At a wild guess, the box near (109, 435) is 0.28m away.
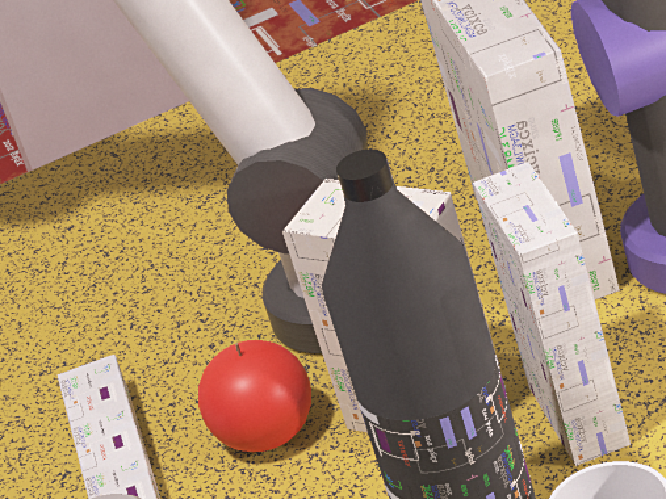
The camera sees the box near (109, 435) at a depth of 1.81m.
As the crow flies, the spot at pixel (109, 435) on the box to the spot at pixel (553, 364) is 0.34m.
